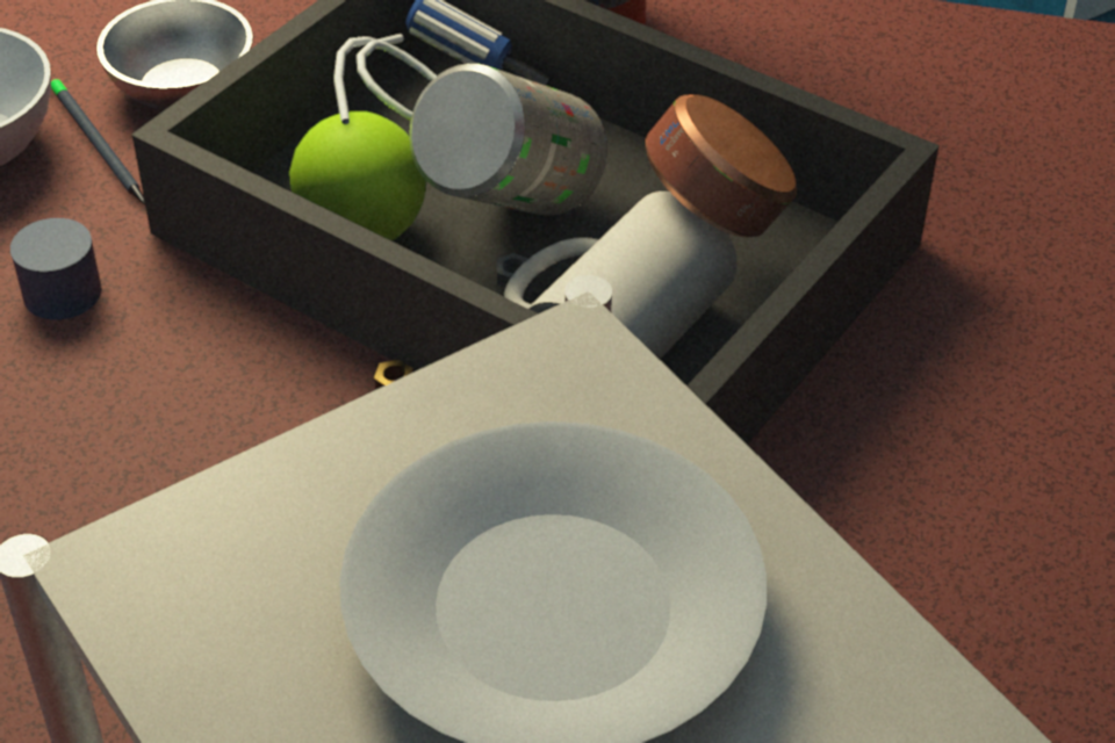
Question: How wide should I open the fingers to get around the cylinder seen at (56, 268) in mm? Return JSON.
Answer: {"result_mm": 44}

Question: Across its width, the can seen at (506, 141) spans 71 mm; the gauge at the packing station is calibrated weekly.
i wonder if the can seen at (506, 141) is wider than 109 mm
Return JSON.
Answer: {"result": false}

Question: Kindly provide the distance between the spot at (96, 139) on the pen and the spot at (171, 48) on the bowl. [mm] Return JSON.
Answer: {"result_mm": 101}

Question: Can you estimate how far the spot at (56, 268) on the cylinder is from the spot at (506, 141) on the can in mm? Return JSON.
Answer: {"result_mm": 263}

